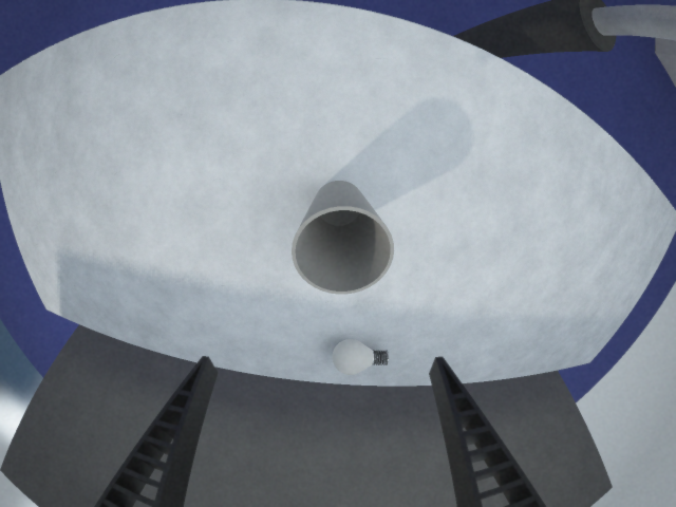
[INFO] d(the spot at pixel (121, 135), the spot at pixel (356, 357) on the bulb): 0.441 metres
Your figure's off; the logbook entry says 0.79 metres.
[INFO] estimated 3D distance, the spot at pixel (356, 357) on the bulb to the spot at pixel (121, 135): 0.79 metres
